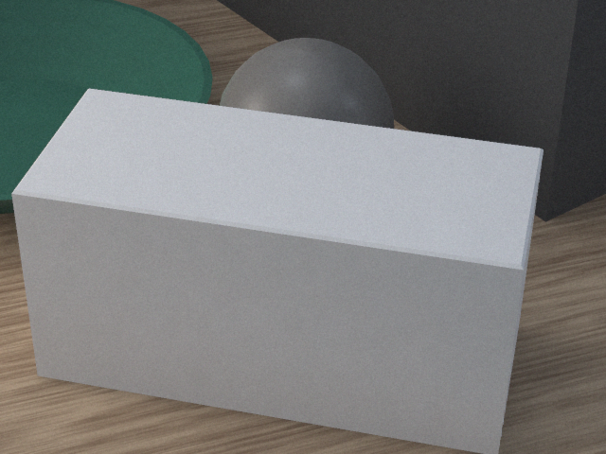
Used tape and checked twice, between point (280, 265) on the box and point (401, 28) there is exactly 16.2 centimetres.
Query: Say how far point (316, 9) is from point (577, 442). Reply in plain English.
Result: It comes to 21.6 centimetres.
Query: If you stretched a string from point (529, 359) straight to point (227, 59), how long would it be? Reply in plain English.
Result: 20 centimetres
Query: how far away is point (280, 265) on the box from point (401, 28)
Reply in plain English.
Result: From what you told me, 16.2 centimetres.
